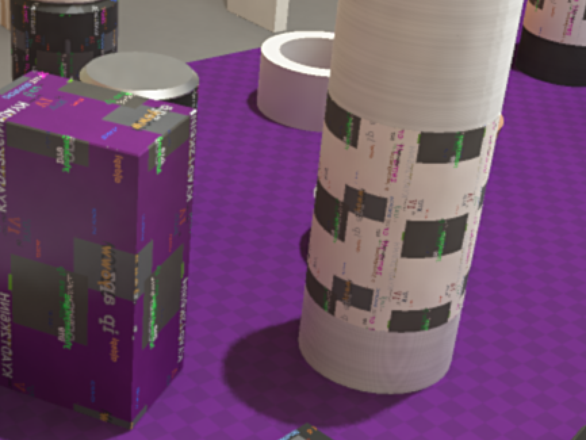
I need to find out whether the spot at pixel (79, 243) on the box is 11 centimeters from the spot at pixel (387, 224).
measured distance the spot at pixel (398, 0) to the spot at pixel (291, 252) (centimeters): 26
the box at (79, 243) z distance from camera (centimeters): 53
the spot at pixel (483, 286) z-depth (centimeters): 73
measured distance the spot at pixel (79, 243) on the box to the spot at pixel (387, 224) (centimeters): 15
